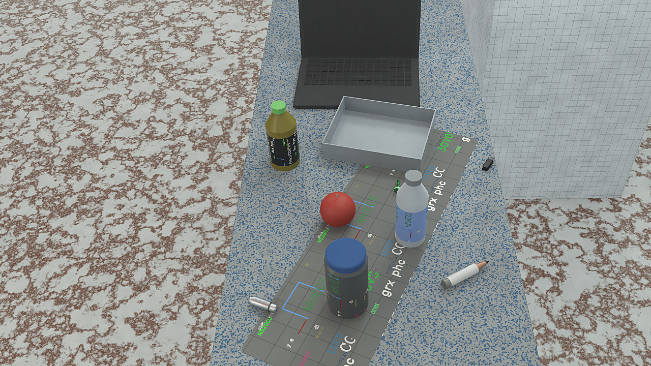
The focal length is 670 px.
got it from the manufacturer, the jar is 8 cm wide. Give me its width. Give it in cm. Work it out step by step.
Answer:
Actual size ~ 8.0 cm (as stated)
Answer: 8.0 cm
